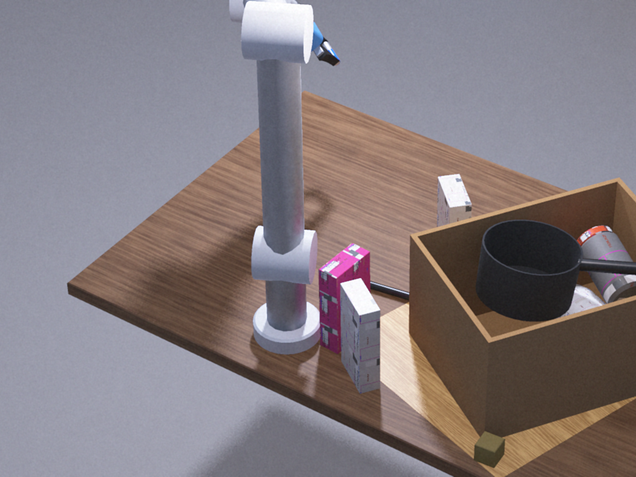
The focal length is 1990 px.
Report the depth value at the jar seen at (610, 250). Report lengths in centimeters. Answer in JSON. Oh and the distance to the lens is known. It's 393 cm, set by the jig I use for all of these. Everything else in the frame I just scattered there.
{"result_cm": 393}

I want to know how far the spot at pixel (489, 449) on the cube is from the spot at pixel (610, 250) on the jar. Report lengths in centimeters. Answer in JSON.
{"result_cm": 48}

